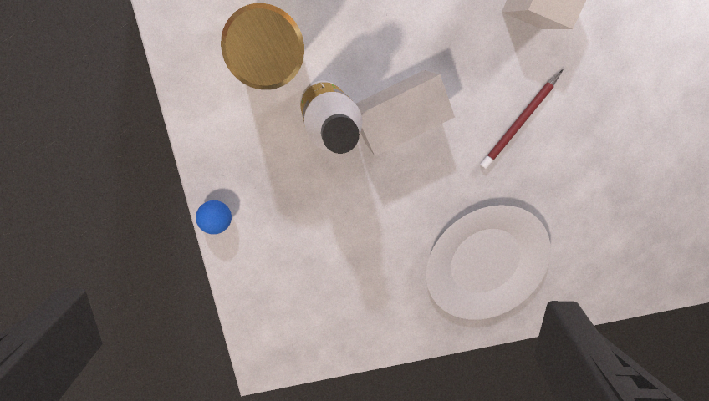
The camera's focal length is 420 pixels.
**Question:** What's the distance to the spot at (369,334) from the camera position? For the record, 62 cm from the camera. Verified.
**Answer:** 62 cm

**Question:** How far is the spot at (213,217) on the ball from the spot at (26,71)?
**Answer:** 111.3 cm

